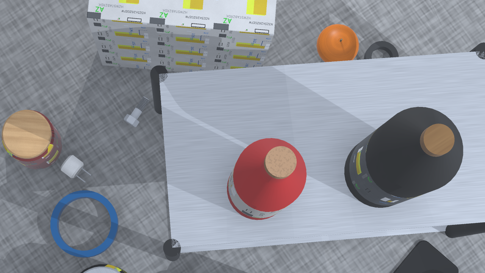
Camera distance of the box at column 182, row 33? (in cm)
The distance from the camera to the box at column 182, row 33 is 137.3 centimeters.

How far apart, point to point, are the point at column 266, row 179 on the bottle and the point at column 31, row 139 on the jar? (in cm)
A string stretched from the point at column 266, row 179 on the bottle to the point at column 31, row 139 on the jar would measure 48.1 centimeters.

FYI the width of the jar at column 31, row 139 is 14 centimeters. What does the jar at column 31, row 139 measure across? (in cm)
Width-wise, the jar at column 31, row 139 comes in at 14 centimeters.

